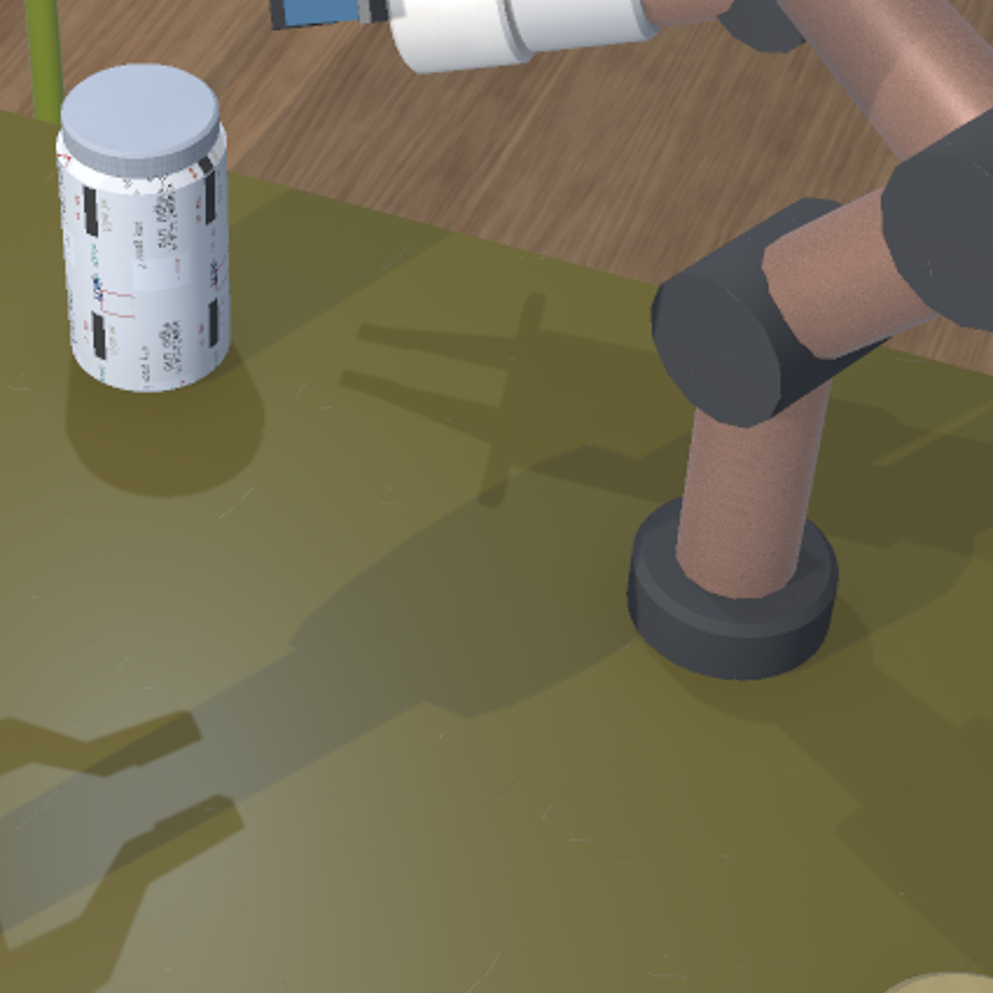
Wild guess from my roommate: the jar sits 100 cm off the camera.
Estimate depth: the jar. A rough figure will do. 115 cm
